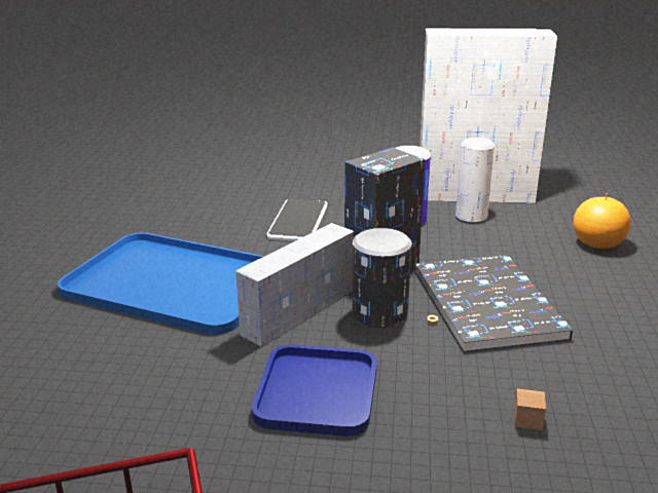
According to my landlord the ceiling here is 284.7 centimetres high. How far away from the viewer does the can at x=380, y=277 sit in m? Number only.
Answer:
0.919
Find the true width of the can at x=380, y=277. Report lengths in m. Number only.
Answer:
0.071
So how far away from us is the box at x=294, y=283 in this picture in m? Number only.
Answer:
0.932
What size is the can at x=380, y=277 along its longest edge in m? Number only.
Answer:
0.126
